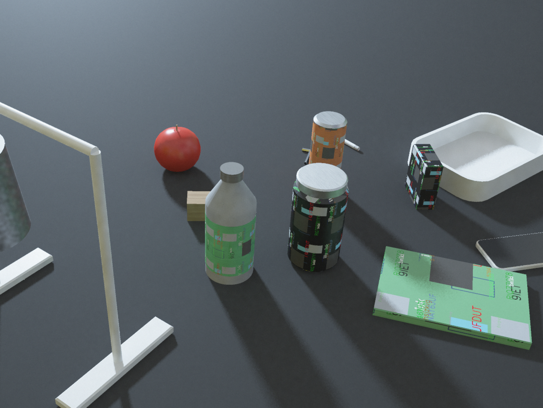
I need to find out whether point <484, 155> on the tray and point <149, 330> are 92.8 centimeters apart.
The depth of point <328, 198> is 86.7 centimeters.
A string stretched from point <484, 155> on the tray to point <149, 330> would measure 72.9 centimeters.
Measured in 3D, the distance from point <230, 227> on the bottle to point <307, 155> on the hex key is 37.8 centimeters.
